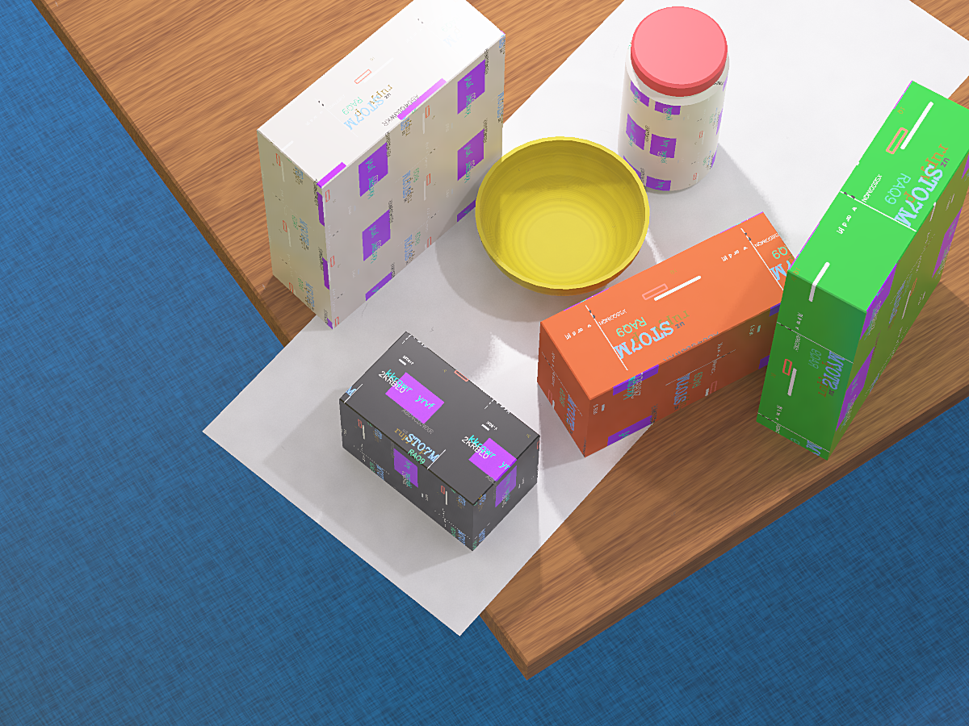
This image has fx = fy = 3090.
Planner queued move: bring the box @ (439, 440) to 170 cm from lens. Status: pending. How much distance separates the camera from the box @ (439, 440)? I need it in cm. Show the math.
True size ≈ 13.8 cm
Edges: (361, 377), (518, 502)
Size in pixels = √((518 − 361)² + (502 − 377)²) = 201 px
Depth = focal length × true size ÷ size in pixels = 3090 × 13.8 ÷ 201 = 212.1 cm
